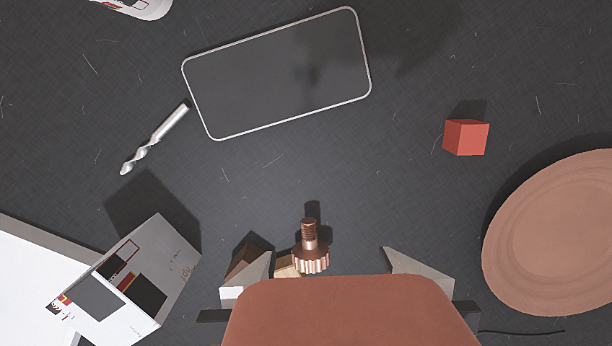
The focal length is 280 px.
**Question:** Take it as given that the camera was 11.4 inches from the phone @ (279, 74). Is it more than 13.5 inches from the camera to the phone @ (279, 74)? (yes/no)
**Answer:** no

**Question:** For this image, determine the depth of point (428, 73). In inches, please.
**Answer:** 11.8

